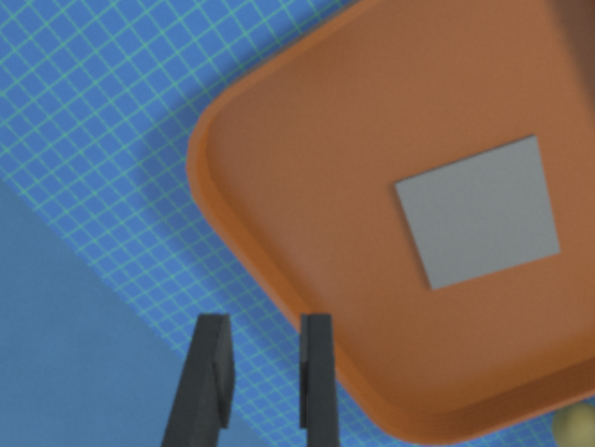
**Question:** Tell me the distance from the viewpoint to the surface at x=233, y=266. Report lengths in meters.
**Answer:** 0.343

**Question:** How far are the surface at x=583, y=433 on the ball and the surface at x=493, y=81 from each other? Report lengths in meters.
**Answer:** 0.262

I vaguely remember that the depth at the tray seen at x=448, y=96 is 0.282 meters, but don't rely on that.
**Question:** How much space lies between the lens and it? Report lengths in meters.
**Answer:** 0.274

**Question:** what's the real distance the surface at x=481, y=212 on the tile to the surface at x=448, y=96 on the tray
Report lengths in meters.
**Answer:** 0.077

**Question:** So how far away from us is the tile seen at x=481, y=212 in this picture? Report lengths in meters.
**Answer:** 0.304

